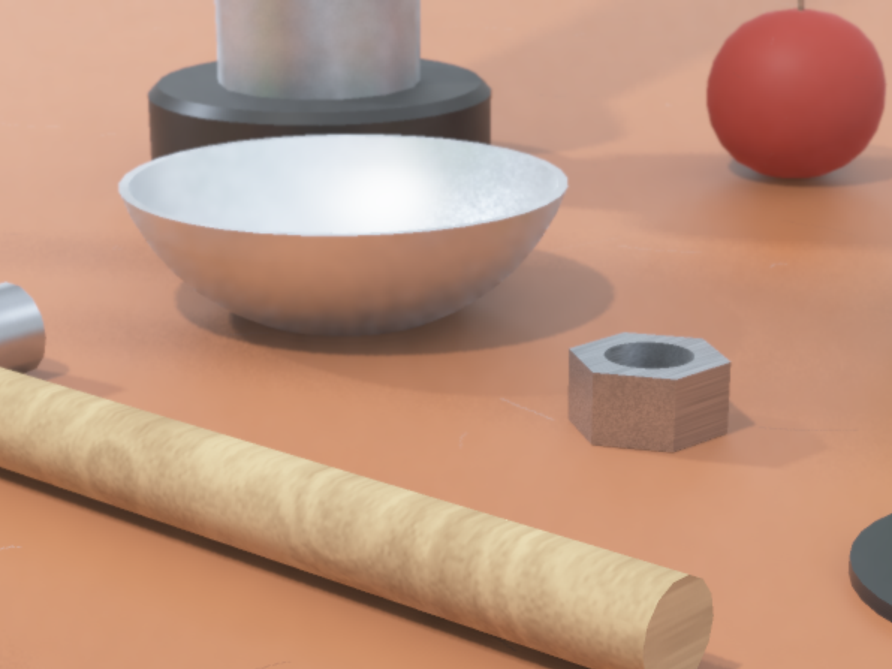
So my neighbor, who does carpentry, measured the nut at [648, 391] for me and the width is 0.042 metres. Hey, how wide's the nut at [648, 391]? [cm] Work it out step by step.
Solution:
Actual size ≈ 4.2 cm (your figure)
There's nothing to calculate: the width is 4.2 cm.
